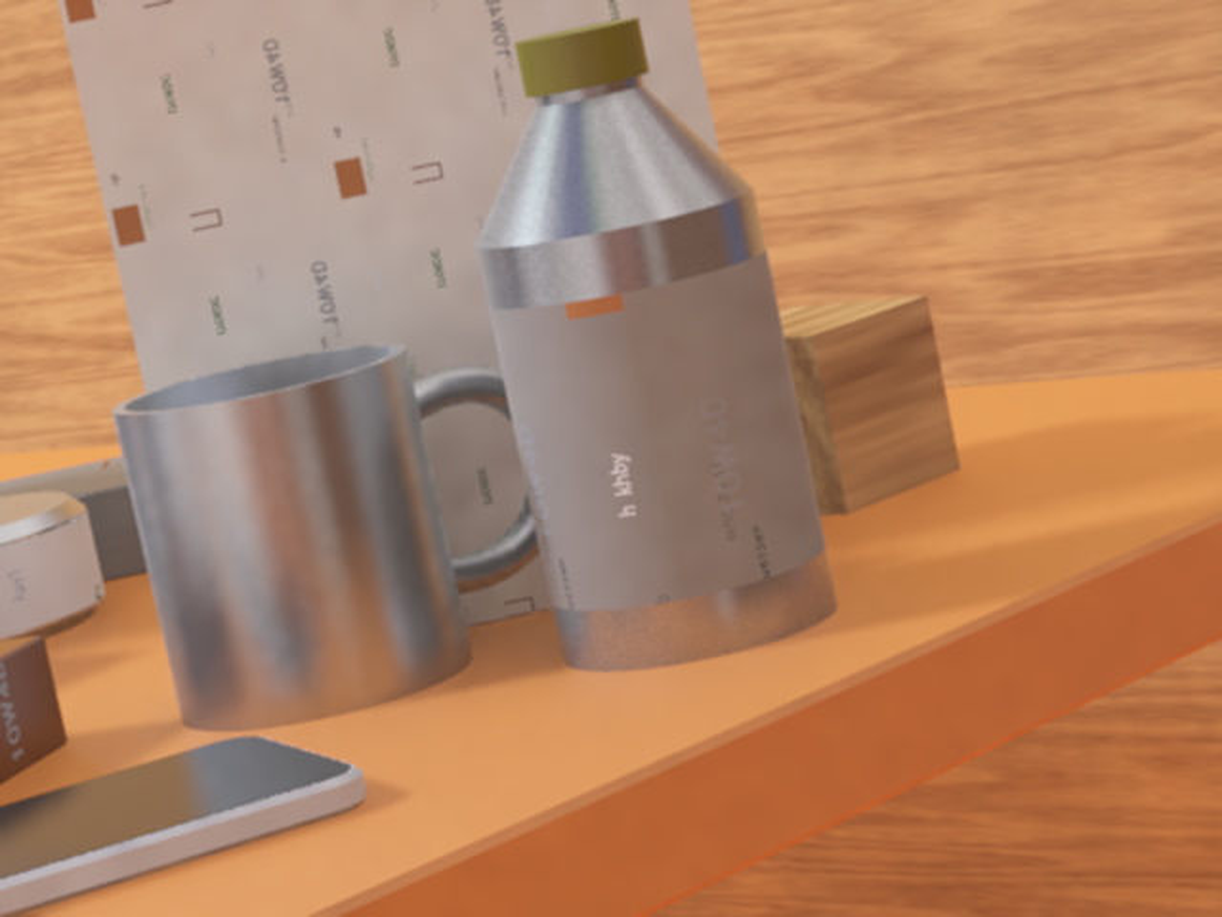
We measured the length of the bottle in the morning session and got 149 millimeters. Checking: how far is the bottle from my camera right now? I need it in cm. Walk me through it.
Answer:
Physical span = 14.9 cm (your figure)
Opposite edges: (576, 29), (705, 658)
Span in pixels = √((705 - 576)² + (658 - 29)²) = 642 px
Focal length ≈ 3990 px
Distance from the camera = focal length × physical span / span in pixels = 3990 × 14.9 / 642 = 92.6 cm
